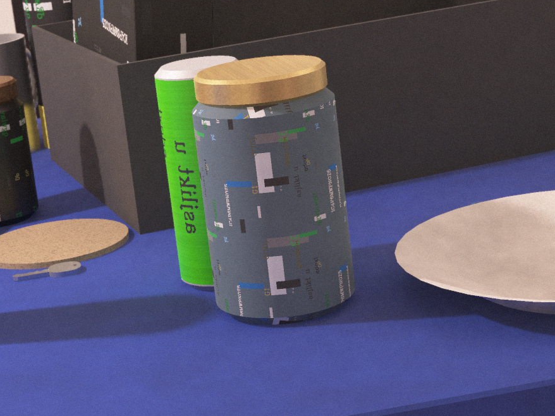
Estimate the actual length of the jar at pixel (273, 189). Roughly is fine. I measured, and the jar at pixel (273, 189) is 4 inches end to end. 4 inches
